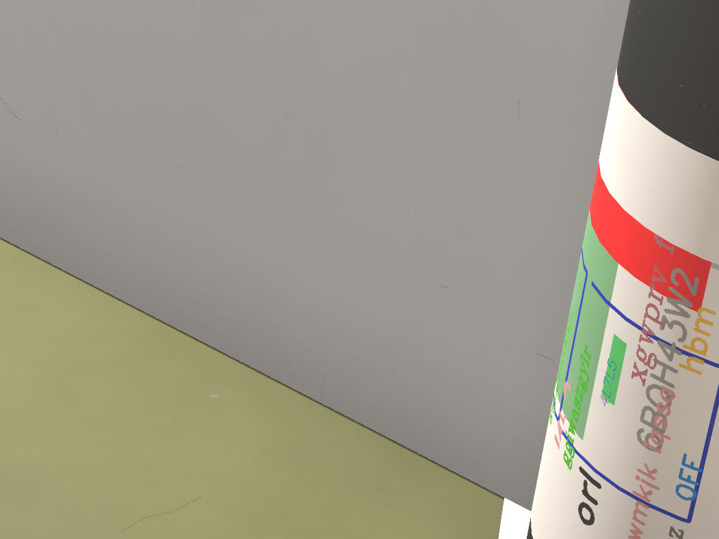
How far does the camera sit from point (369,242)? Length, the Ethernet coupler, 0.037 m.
0.596 m
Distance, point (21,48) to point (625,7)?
0.21 m
